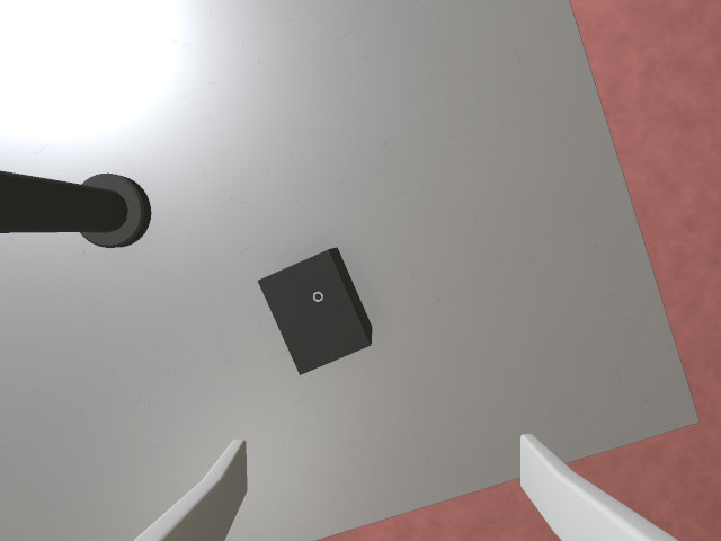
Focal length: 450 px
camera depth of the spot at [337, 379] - 57.2 centimetres
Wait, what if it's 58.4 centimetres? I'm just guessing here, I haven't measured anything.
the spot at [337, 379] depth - 57.2 centimetres
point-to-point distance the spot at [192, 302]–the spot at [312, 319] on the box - 19.3 centimetres
